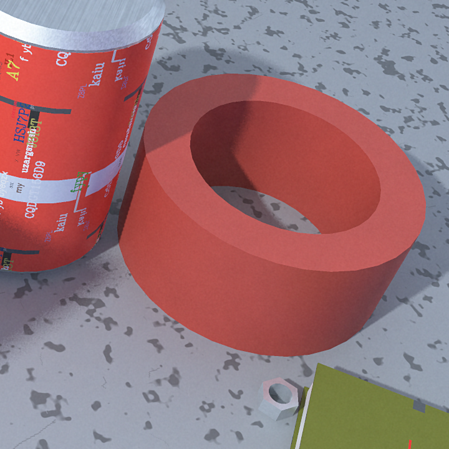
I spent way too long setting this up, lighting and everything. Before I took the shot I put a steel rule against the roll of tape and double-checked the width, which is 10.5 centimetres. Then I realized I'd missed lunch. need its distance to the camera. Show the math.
True size = 10.5 cm (given)
Endpoints: (132, 168), (401, 263)
Size in the image = sqrt((401 - 132)^2 + (263 - 168)^2) = 285 px
Focal length ≈ 1000 px
Distance from the camera = focal length * true size / size in the image = 1000 * 10.5 / 285 = 36.8 cm
